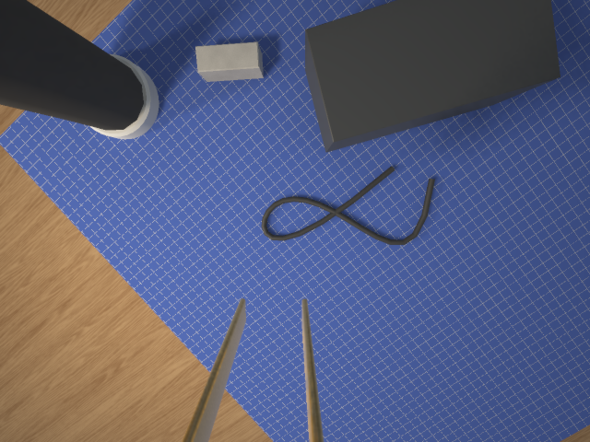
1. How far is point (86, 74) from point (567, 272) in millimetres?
Straight line: 560 mm.
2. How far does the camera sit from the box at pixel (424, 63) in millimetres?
219 mm or so.
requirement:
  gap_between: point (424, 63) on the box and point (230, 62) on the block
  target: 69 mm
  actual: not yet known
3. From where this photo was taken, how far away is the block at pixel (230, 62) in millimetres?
272 mm or so.
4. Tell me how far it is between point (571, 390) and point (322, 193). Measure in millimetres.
Close to 432 mm.
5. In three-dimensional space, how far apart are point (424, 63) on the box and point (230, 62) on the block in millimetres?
~191 mm
